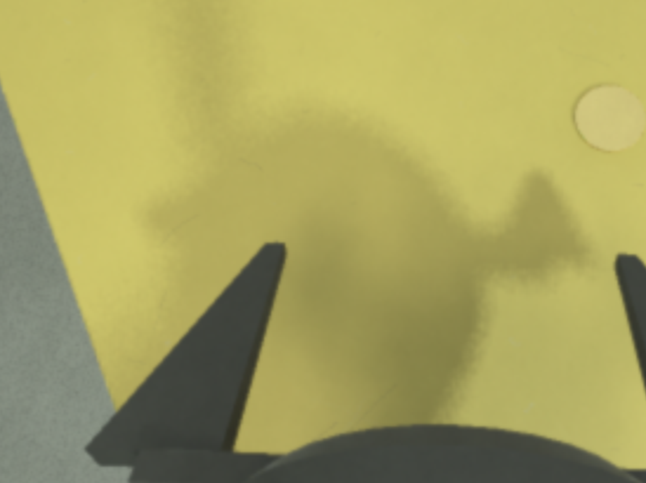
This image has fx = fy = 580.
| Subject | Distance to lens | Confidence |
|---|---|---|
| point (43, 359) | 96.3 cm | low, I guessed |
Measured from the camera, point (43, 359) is 107.4 cm away.
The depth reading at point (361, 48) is 19 cm.
